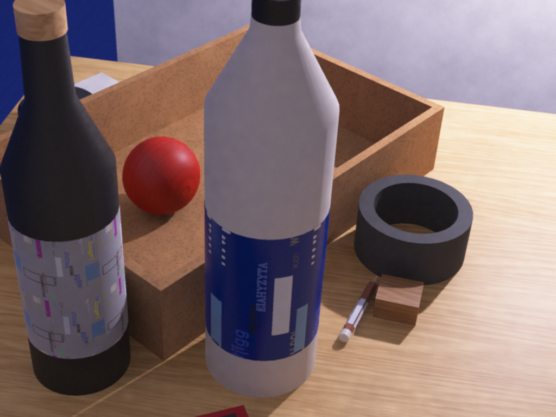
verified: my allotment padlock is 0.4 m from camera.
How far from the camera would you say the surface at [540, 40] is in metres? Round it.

1.29 m

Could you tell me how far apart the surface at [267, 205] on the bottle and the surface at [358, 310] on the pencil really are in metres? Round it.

0.21 m

